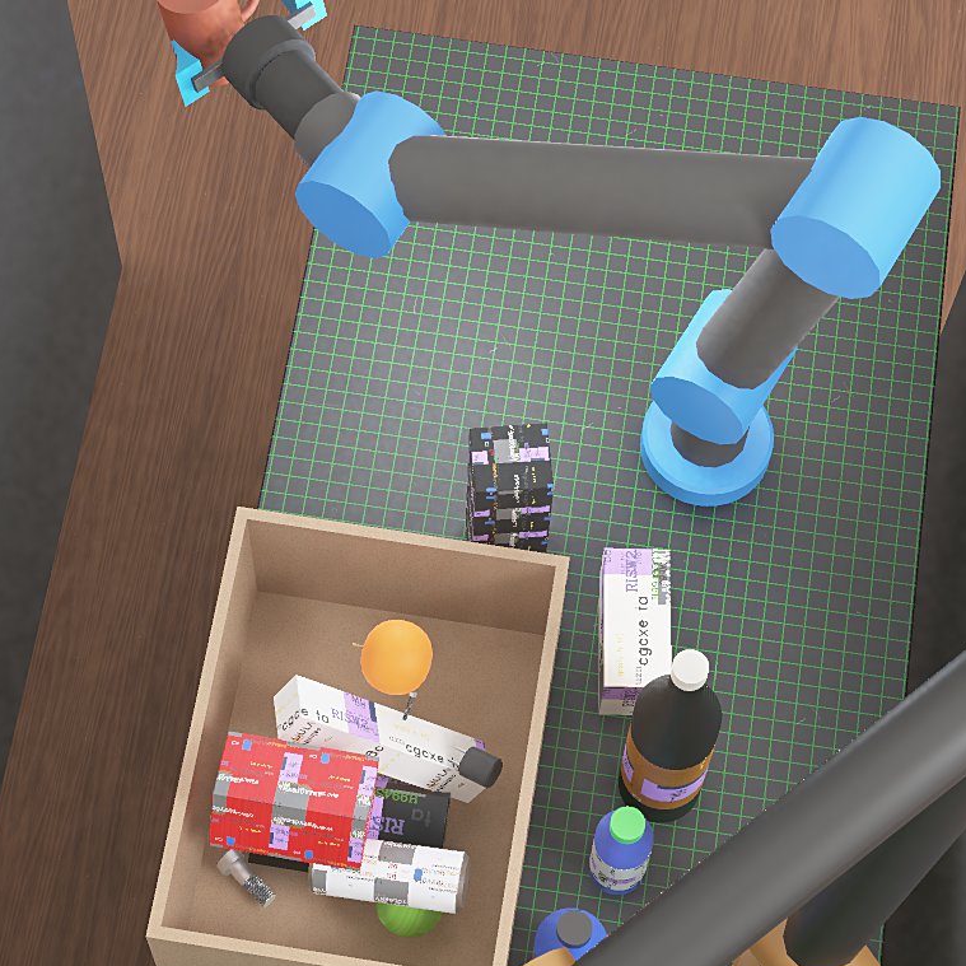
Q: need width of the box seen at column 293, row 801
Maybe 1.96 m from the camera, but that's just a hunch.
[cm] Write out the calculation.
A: Depth: about 219.8 cm
Edge pixels: (214, 787), (370, 814)
Apparent size = sqrt((370 - 214)^2 + (814 - 787)^2) = 158 px
Focal length: about 2620 px
True size = depth * apparent size / focal length = 219.8 * 158 / 2620 = 13.3 cm
